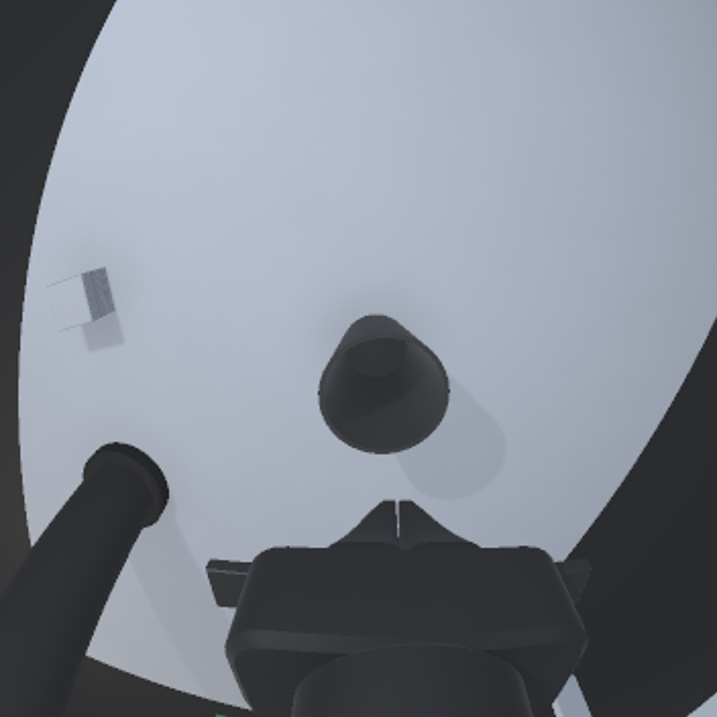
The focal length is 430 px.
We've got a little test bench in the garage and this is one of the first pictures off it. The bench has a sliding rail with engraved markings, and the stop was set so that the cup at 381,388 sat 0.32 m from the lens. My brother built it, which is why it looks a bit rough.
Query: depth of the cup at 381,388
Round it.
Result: 0.32 m
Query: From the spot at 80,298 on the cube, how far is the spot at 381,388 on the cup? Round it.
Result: 0.24 m
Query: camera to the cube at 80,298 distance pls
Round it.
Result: 0.28 m
